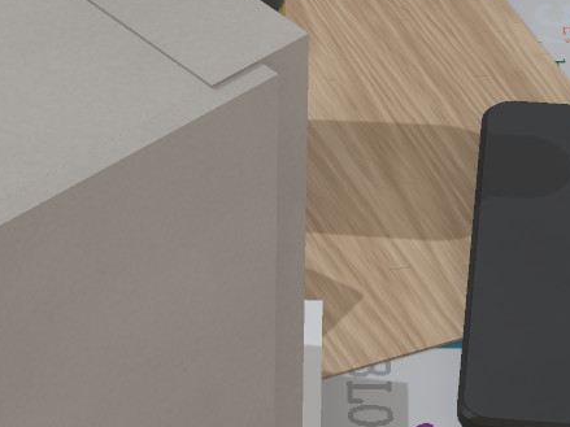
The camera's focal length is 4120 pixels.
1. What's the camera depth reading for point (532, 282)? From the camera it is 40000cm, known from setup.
It looks closer to 130.2cm, so I'd double-check that 40000cm.
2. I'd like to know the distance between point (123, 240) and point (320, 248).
About 77.8cm.
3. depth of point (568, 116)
About 136.7cm.
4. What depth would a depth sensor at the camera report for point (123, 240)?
About 54.9cm.
